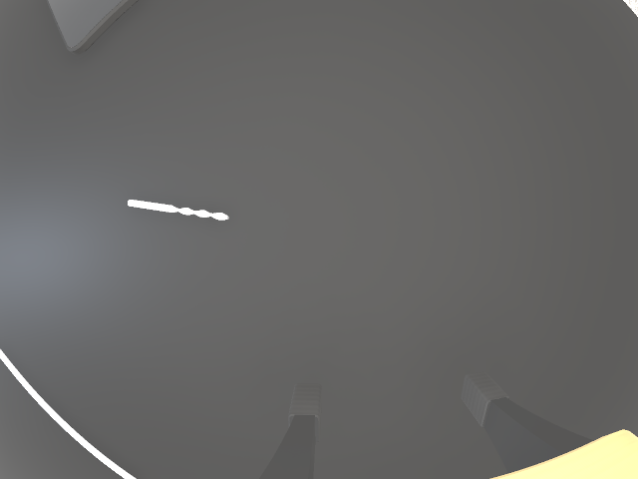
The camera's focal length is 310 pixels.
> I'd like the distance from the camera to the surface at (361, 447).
0.126m
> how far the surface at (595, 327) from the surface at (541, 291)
0.055m
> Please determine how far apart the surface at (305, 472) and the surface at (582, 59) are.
0.222m
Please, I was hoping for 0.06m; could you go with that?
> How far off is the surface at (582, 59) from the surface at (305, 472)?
0.222m
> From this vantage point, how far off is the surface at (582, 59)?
0.109m
